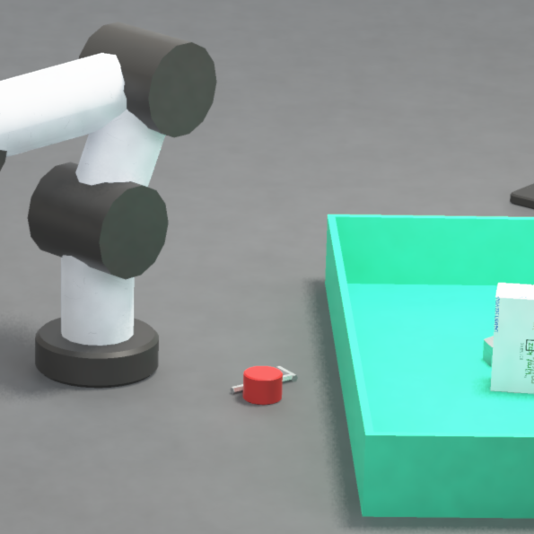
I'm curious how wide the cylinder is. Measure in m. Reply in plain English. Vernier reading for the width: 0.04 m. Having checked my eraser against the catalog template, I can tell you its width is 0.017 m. According to the information above, 0.04 m.
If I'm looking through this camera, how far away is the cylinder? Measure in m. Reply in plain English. 3.24 m.
